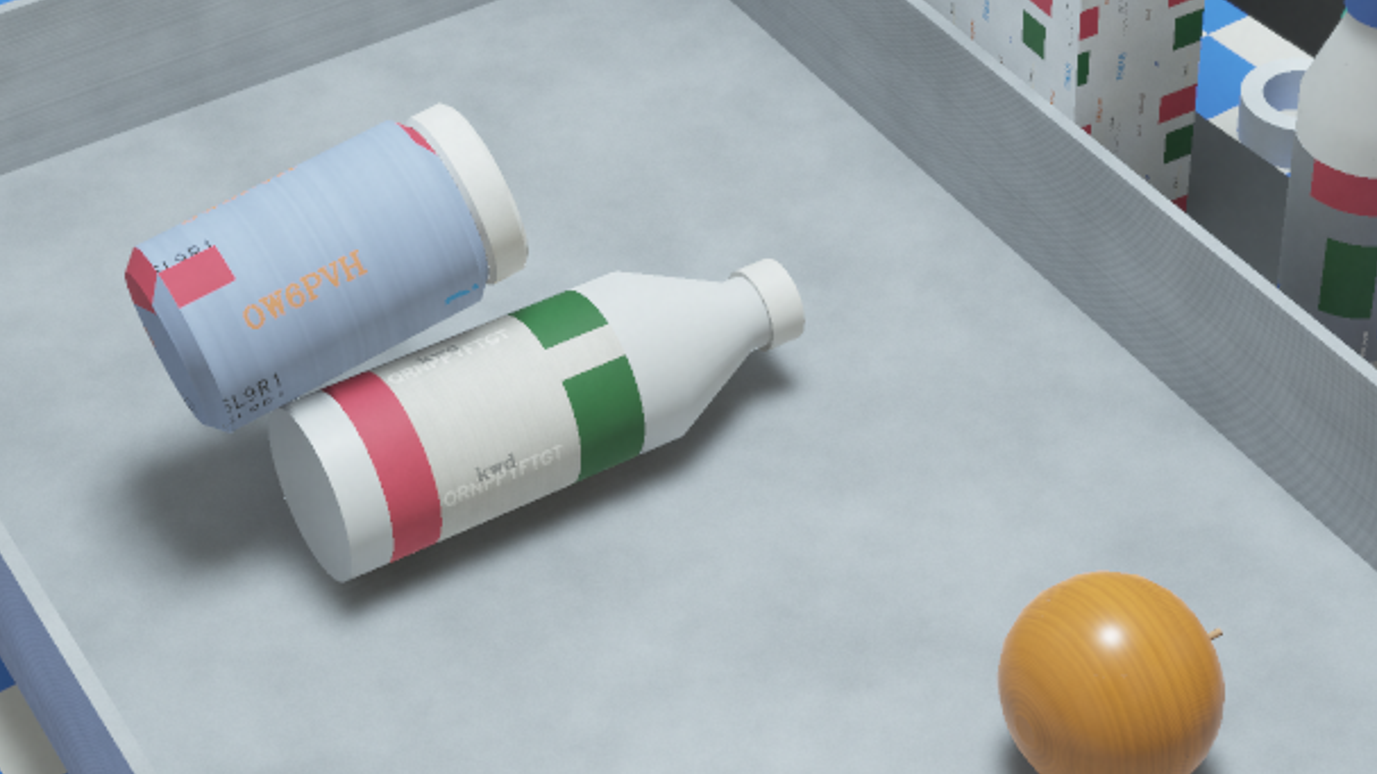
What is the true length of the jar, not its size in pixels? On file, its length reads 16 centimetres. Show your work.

Real size = 16.0 cm (given)
So the length is 16.0 cm.
